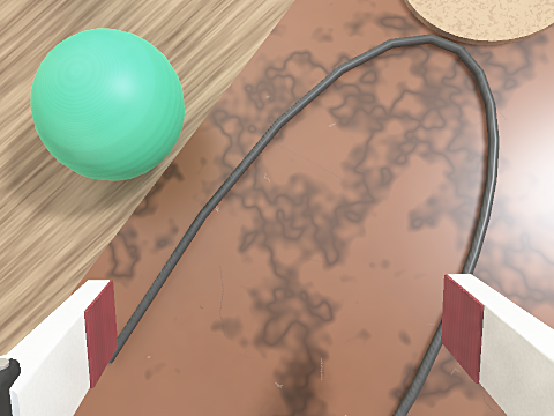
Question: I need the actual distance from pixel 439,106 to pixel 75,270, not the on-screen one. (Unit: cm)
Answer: approx 19.2 cm

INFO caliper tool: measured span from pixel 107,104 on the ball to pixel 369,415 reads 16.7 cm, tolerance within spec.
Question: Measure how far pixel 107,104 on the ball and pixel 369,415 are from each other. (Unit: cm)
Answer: It's 16.7 cm, as stated.

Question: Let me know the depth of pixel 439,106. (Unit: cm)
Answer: 24.7 cm.

